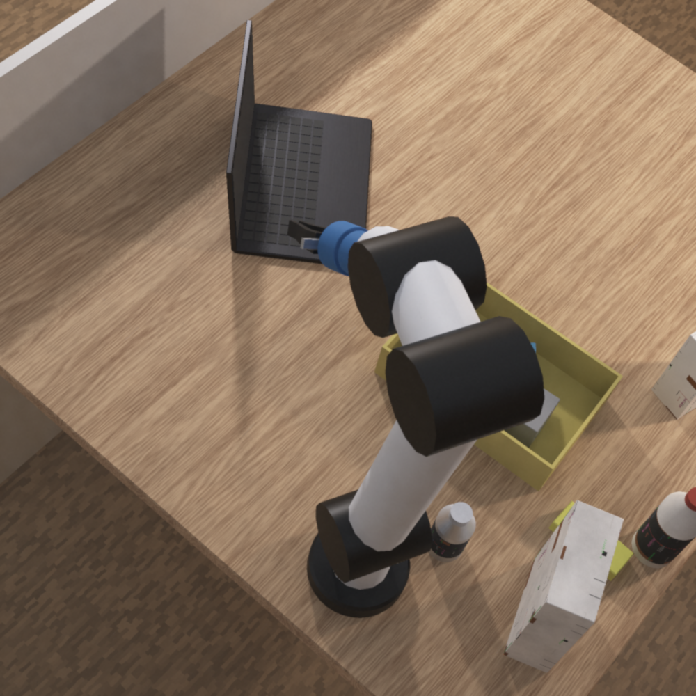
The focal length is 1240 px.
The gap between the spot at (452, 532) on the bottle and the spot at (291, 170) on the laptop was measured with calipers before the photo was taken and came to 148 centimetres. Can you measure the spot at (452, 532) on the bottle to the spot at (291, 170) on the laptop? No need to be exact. 148 centimetres
